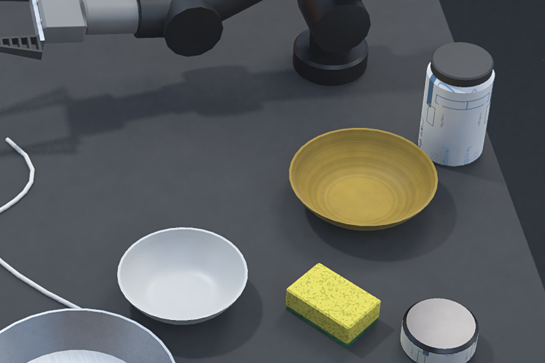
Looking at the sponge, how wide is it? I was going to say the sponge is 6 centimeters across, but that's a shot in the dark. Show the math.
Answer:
Distance ≈ 169.3 cm
Opposite edges: (317, 328), (348, 280)
Size in the image = √((348 - 317)² + (328 - 280)²) = 57 px
Focal length ≈ 1460 px
Physical size = distance · size in the image / focal length = 169.3 · 57 / 1460 = 6.6 cm
